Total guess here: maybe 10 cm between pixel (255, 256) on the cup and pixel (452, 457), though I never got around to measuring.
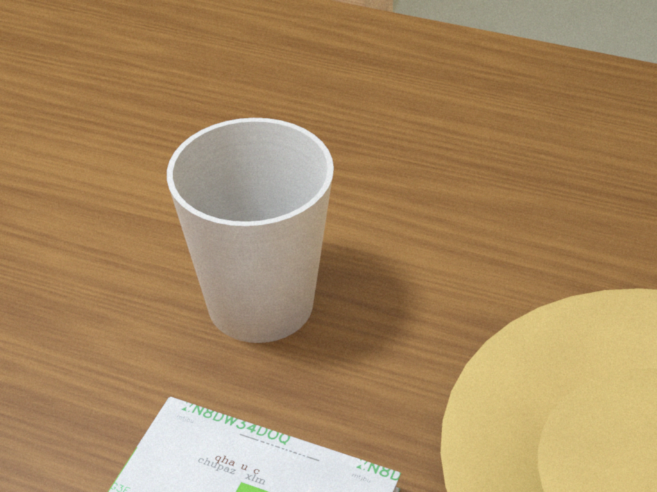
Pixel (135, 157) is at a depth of 80.7 cm.
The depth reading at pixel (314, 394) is 65.9 cm.
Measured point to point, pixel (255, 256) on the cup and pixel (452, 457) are 14.4 cm apart.
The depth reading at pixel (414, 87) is 86 cm.
